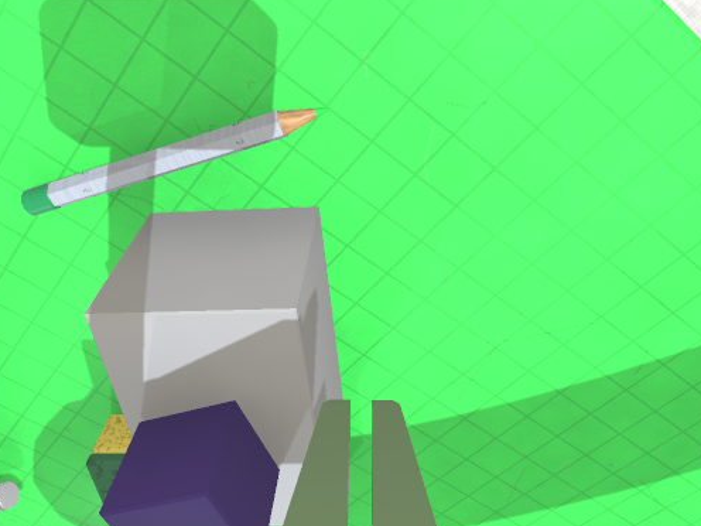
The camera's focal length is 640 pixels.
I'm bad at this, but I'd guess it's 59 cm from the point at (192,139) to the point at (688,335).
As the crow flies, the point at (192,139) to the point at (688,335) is 22 cm.
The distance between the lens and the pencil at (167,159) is 23 cm.
